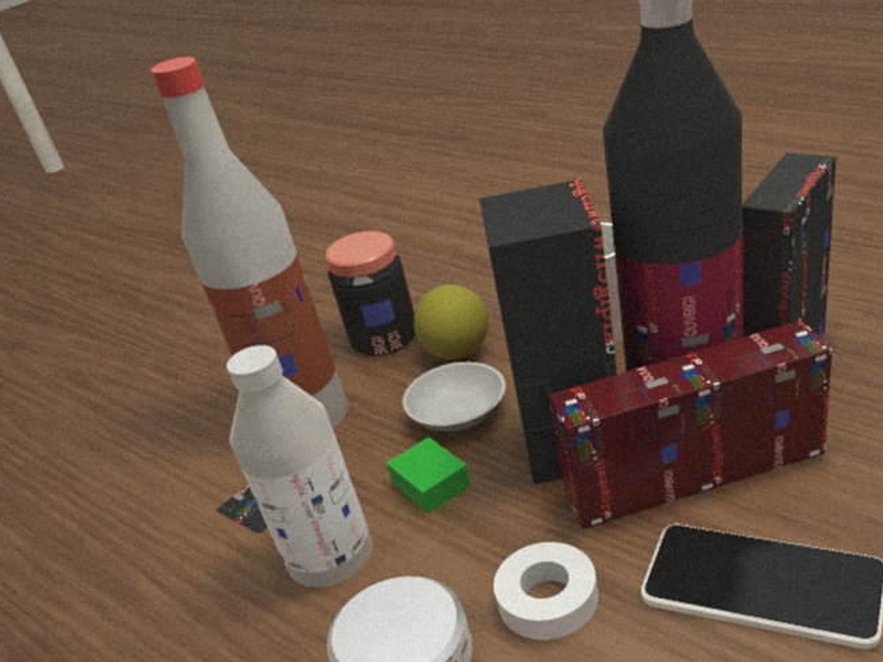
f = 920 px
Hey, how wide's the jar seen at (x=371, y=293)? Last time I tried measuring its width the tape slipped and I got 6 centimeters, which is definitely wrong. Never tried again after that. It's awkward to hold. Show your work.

Depth ≈ 82.3 cm
Edges: (337, 303), (405, 284)
Apparent span = sqrt((405 - 337)^2 + (303 - 284)^2) = 71 px
Real span = depth * apparent span / focal length = 82.3 * 71 / 920 = 6.4 cm
